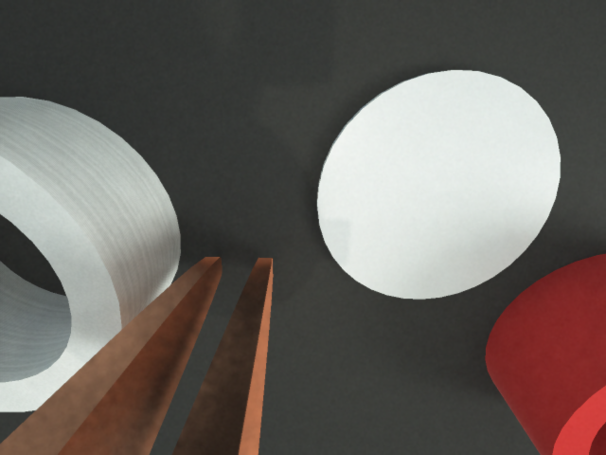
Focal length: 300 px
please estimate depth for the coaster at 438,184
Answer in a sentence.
The camera is separated from the coaster at 438,184 by 12 centimeters.
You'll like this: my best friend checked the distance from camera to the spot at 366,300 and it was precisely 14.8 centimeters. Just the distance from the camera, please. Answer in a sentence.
Along the camera's viewing axis, the spot at 366,300 is 14.8 centimeters out.
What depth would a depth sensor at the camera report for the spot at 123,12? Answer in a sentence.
Along the camera's viewing axis, the spot at 123,12 is 10.2 centimeters out.
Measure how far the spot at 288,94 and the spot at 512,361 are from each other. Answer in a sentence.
The segment joining the spot at 288,94 and the spot at 512,361 has a length of 15.2 centimeters.
